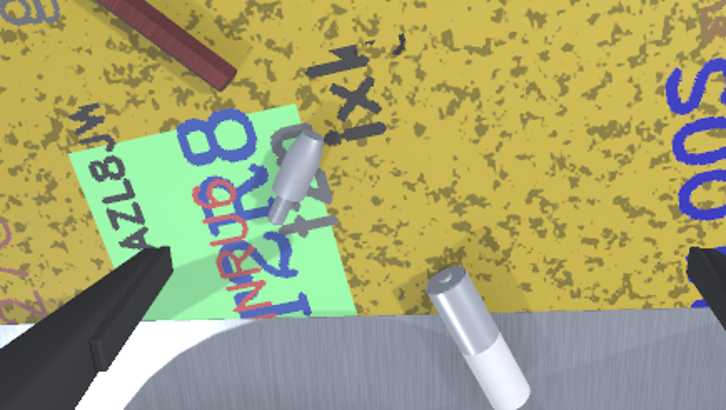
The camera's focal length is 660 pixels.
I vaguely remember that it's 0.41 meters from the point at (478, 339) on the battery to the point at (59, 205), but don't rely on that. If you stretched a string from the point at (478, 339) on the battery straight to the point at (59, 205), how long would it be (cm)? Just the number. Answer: 14
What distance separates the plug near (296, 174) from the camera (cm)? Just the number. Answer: 19.9
